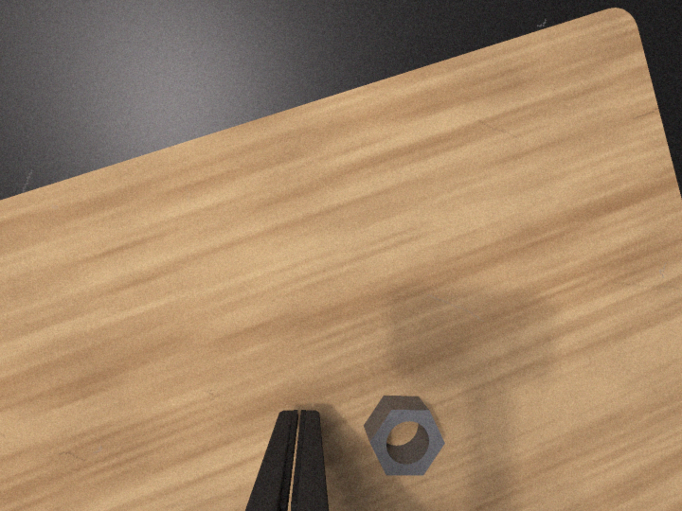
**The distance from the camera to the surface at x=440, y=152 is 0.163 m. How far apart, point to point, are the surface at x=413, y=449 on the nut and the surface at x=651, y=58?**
around 0.194 m

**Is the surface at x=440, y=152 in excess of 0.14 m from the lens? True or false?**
true

